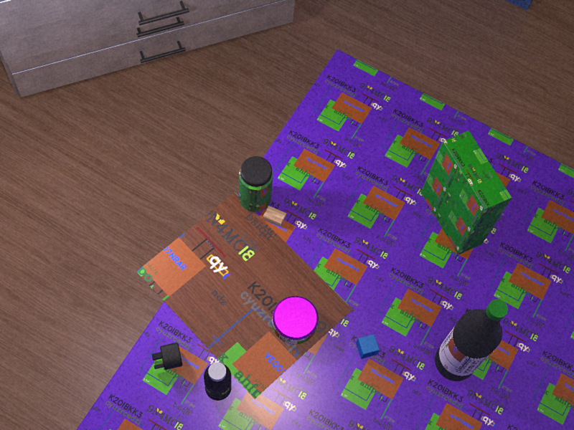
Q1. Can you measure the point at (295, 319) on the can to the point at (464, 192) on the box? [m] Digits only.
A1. 0.38

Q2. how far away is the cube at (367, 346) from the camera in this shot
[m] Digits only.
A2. 1.64

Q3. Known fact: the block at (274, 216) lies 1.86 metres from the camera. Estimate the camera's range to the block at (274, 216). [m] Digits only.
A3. 1.86

